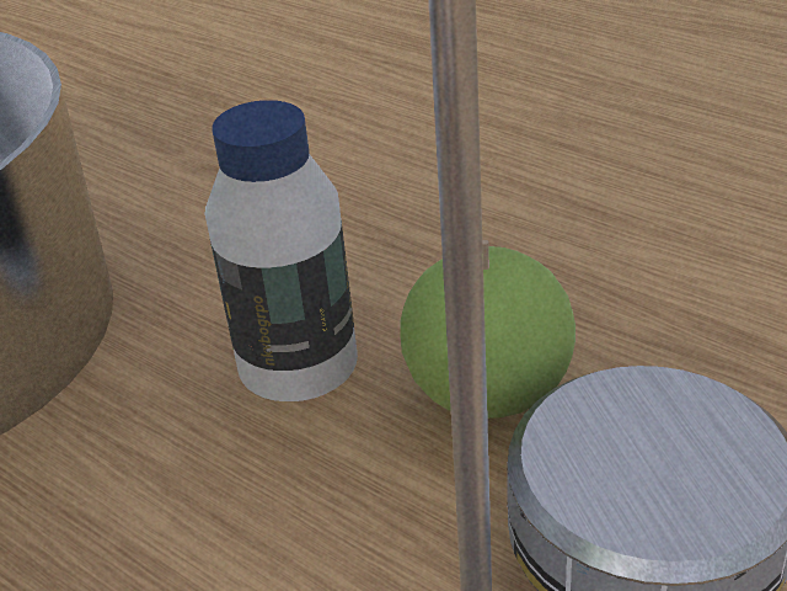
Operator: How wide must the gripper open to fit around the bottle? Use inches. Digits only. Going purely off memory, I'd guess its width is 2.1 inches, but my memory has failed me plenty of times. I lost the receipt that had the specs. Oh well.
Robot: 1.7
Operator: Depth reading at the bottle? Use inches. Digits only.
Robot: 14.3
